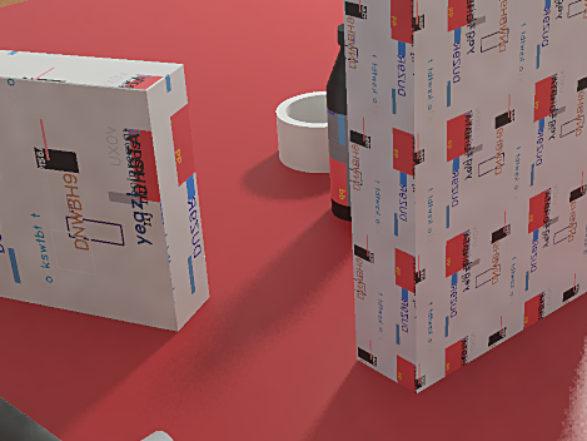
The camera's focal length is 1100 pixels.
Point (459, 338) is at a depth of 76.2 centimeters.
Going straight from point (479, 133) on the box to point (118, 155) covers 25.4 centimeters.
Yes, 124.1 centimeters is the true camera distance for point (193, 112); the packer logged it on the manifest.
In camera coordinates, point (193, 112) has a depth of 124.1 centimeters.
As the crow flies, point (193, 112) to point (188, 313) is 44.1 centimeters.
